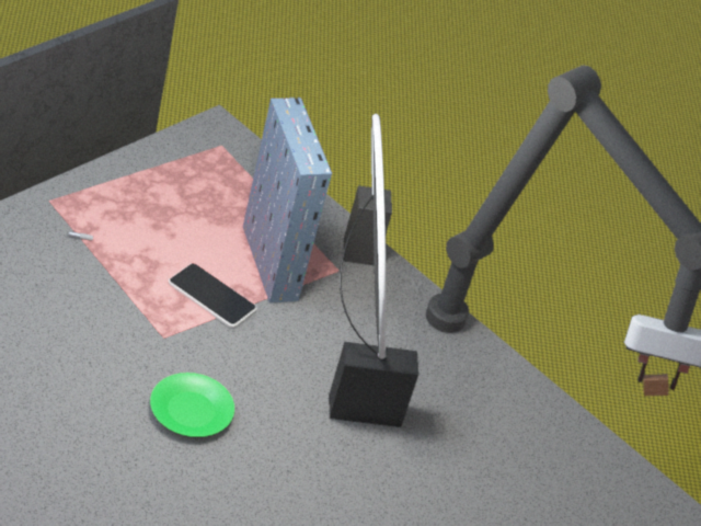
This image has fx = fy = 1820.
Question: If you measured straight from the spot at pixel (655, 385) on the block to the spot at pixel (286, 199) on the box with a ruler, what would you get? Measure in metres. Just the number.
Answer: 0.71

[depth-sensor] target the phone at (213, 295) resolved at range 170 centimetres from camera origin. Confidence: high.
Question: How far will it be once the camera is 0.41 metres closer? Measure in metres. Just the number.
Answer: 1.29

